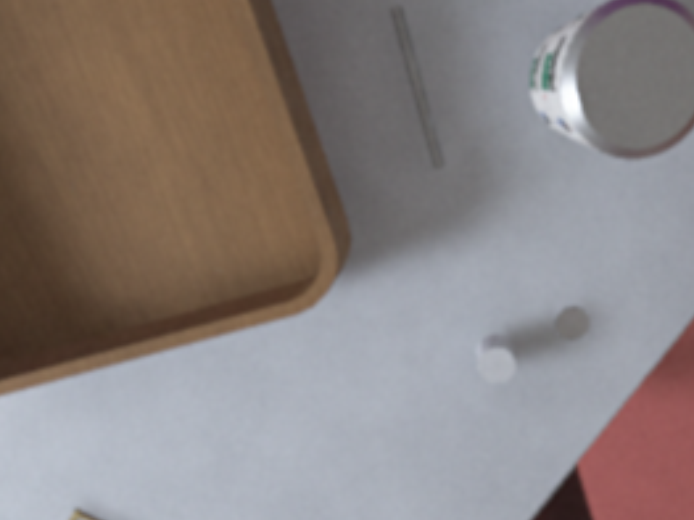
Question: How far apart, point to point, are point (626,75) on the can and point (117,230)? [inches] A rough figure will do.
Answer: It comes to 11 inches.

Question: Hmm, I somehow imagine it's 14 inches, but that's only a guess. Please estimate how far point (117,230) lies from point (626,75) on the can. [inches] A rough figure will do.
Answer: About 11 inches apart.

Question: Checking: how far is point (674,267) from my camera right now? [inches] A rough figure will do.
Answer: That's 15 inches.

